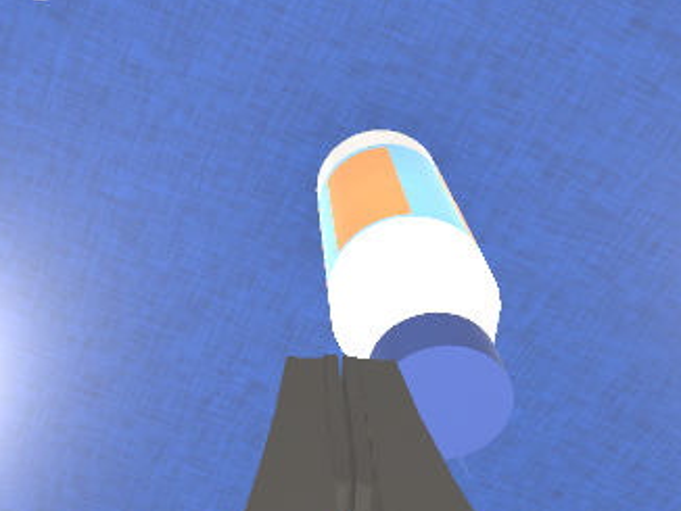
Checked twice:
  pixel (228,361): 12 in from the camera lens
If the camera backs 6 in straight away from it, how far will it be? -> It works out to 18 in.
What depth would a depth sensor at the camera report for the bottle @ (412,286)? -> Depth: 7.1 in.
